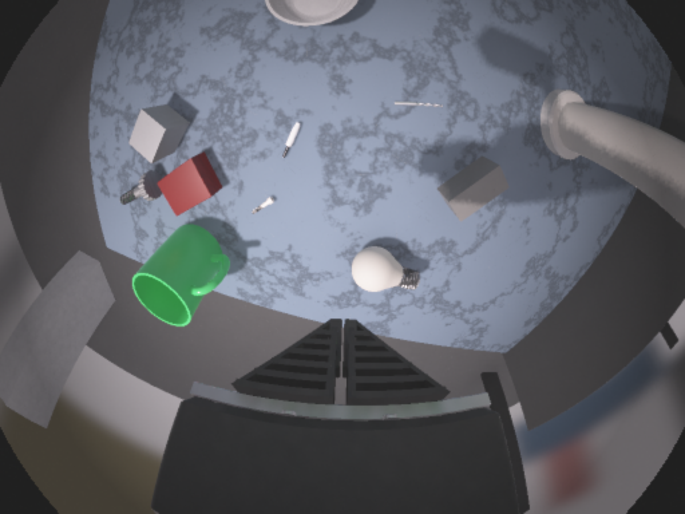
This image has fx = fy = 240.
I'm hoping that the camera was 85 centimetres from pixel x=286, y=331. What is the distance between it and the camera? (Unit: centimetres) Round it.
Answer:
144 centimetres.
